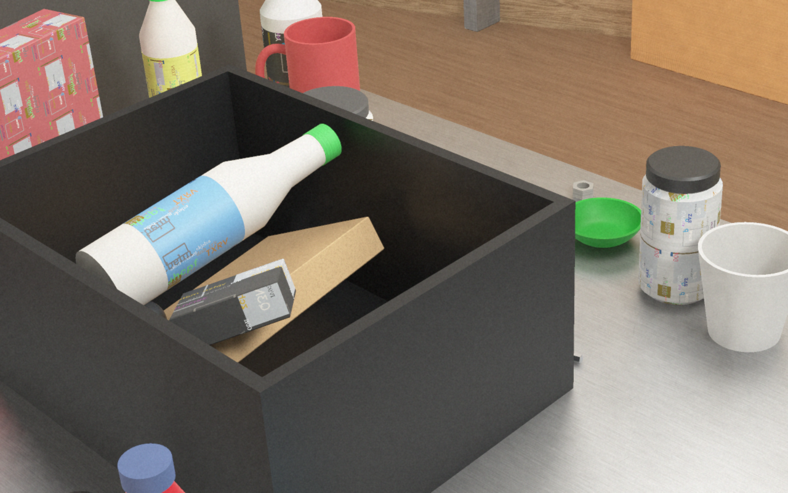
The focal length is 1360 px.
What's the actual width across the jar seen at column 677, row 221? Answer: 6.1 centimeters
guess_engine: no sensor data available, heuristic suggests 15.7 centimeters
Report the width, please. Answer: 6.1 centimeters
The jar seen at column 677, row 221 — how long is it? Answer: 13.4 centimeters
